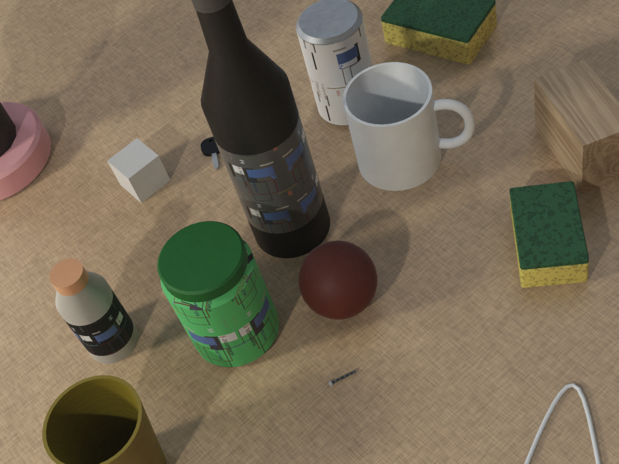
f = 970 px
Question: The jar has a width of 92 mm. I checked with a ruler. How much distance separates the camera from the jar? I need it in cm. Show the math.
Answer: Physical span ≈ 9.2 cm (as stated)
Edge pixels: (175, 312), (262, 275)
Span in pixels = √((262 − 175)² + (312 − 275)²) = 95 px
Distance from the camera = focal length × physical span ÷ span in pixels = 970 × 9.2 ÷ 95 = 93.9 cm
